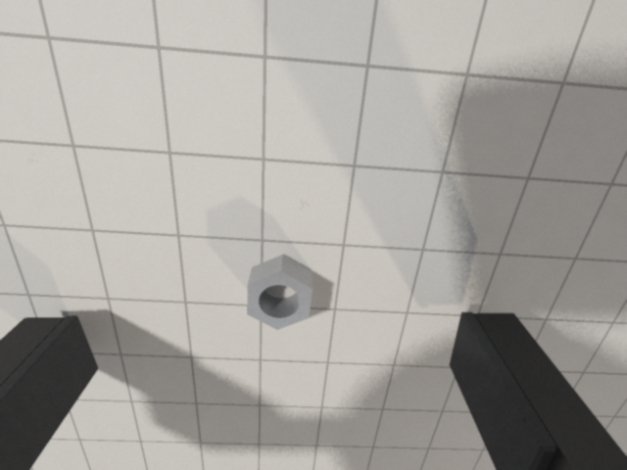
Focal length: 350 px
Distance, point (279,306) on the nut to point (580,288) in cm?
~7cm.
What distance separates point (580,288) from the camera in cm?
~8cm.
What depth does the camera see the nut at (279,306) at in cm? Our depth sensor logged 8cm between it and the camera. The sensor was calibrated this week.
8cm.
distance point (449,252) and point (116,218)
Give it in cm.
~7cm.
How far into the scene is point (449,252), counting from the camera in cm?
~8cm.
